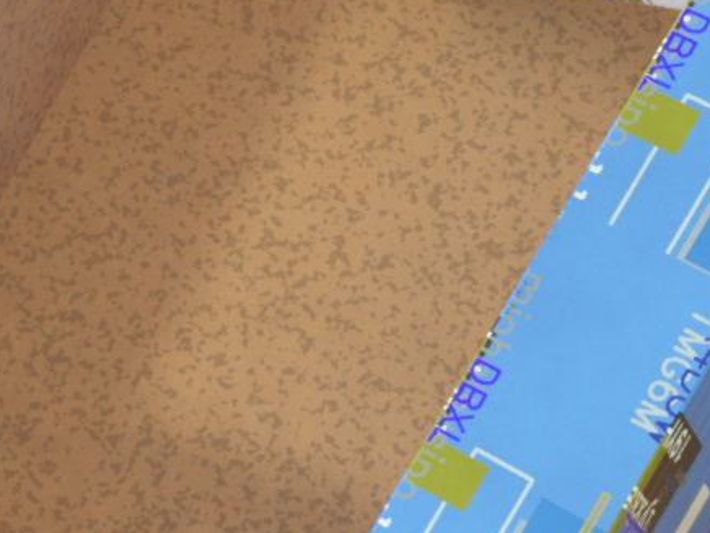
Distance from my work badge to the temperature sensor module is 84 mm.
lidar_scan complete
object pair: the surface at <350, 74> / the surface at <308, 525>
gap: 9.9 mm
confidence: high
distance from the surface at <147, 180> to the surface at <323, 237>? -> 68 mm
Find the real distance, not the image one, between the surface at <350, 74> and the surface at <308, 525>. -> That 9.9 mm doesn't fit this picture. I'd estimate 184 mm.
